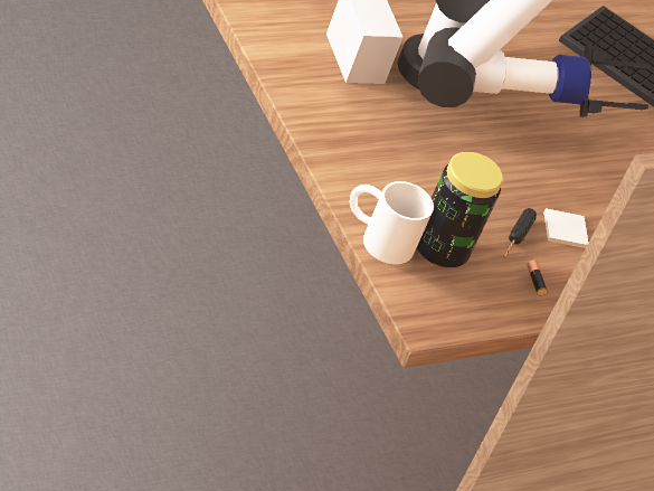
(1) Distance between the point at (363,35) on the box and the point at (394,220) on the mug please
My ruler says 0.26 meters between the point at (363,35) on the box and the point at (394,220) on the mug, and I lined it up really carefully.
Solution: 0.26 meters.
